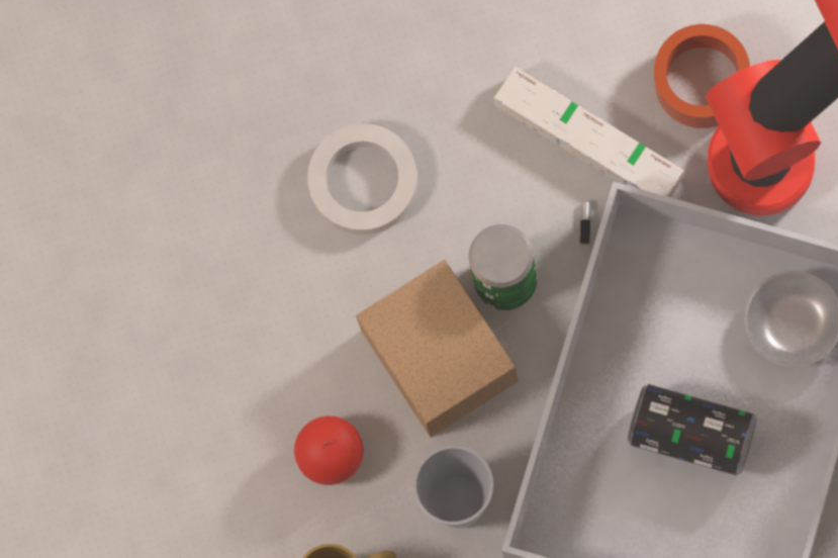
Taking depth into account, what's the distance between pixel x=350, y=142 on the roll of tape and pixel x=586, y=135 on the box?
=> ~0.25 m.
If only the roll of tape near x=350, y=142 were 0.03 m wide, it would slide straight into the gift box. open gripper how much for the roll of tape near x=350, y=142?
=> ~0.11 m.
